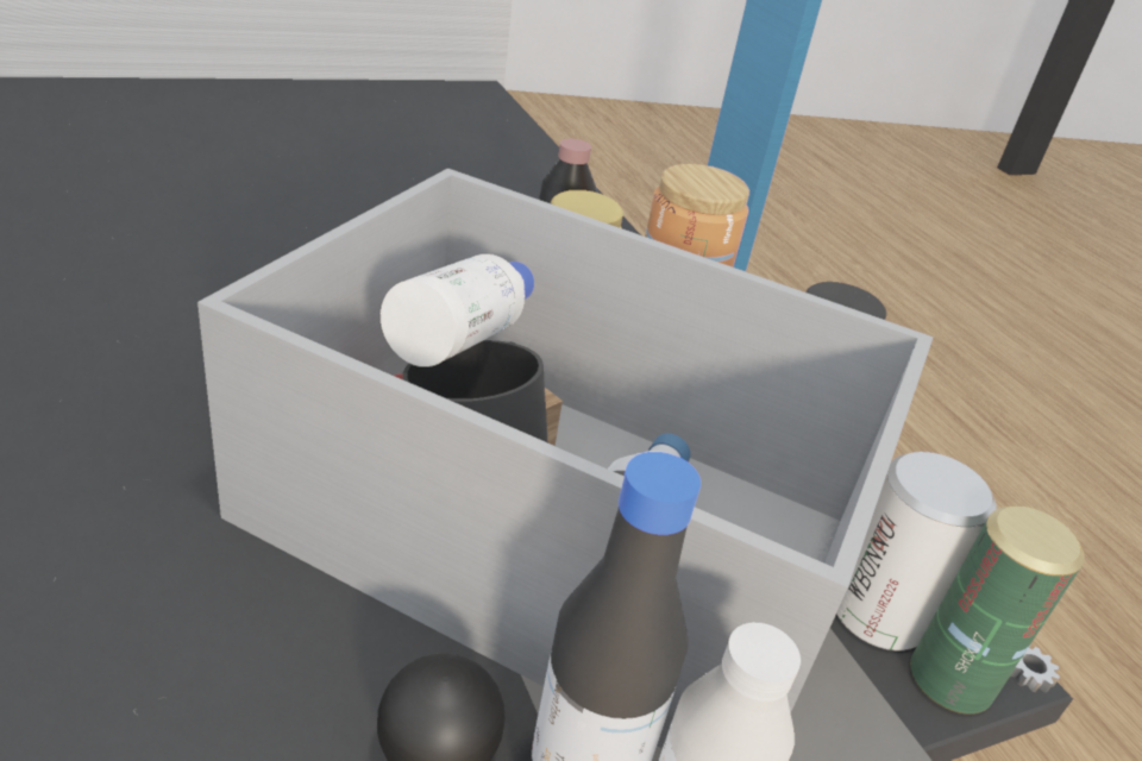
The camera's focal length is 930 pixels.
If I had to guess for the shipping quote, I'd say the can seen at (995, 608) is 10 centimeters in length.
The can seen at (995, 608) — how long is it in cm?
Approximately 14 centimeters.
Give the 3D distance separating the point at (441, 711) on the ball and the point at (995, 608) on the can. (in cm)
Straight line: 31 centimeters.
